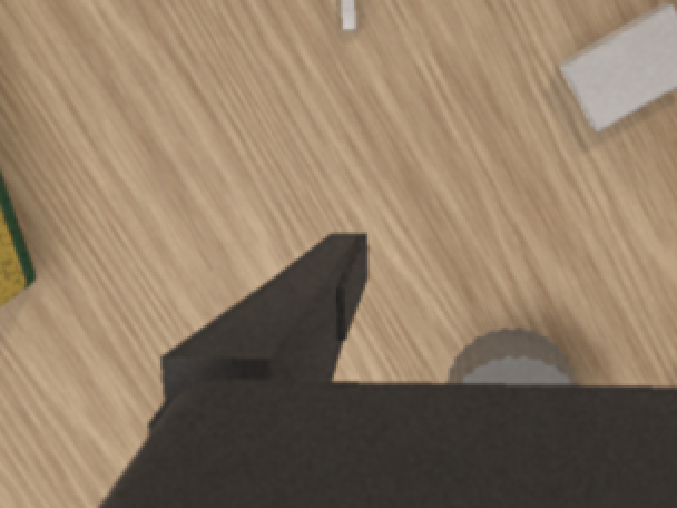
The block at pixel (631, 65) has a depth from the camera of 0.239m.
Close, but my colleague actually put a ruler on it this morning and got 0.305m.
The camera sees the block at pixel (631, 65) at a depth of 0.305m.
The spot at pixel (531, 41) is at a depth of 0.324m.
